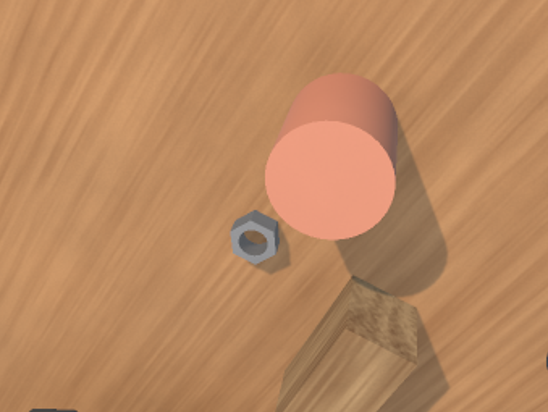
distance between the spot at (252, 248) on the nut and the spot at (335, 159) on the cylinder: 7.4 centimeters.
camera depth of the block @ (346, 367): 22.7 centimeters.
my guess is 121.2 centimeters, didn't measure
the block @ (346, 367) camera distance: 22.7 centimeters.
